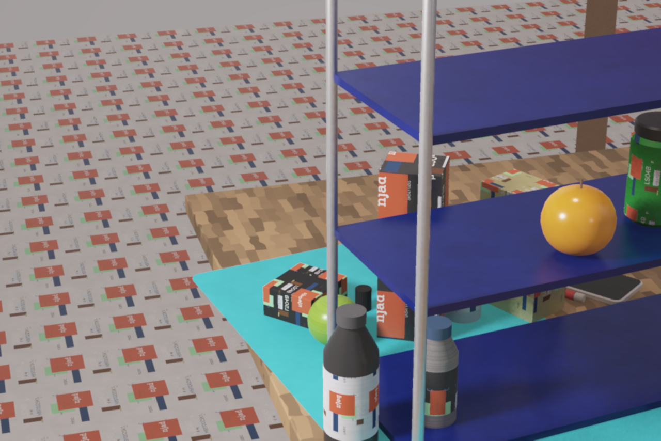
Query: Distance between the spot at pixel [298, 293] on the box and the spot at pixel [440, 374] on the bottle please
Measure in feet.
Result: 1 ft.
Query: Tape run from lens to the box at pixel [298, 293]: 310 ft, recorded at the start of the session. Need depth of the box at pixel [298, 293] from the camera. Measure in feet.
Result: Roughly 5.2 ft. The 310 ft figure must have the wrong number or unit.
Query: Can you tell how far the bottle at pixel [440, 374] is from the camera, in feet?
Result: 4.4 ft.
